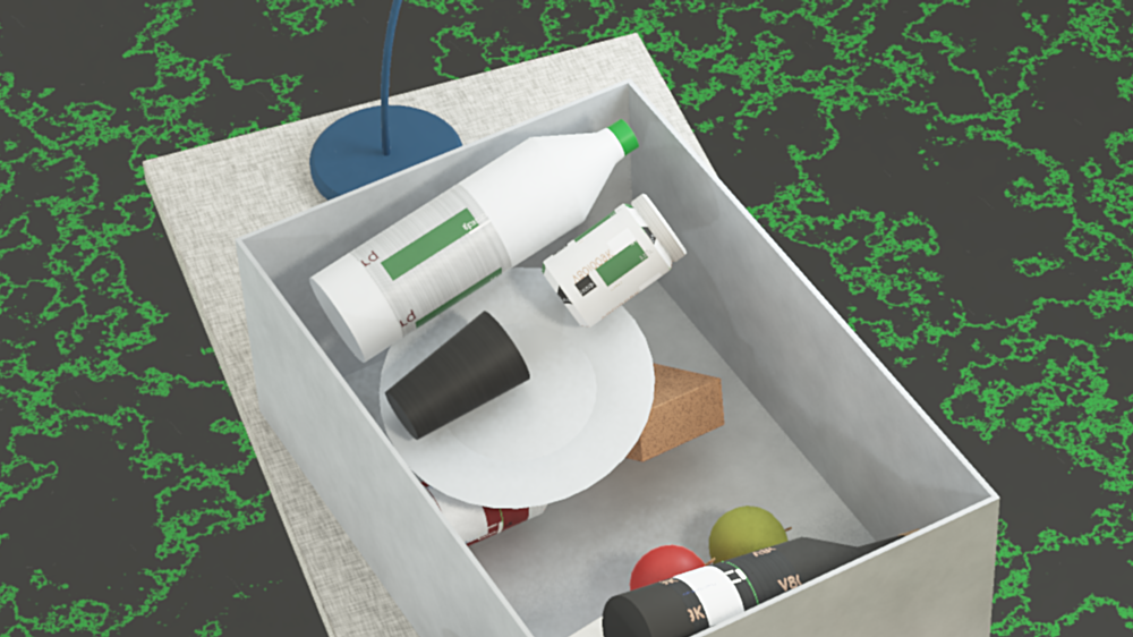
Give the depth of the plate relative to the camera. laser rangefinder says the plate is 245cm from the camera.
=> 245cm
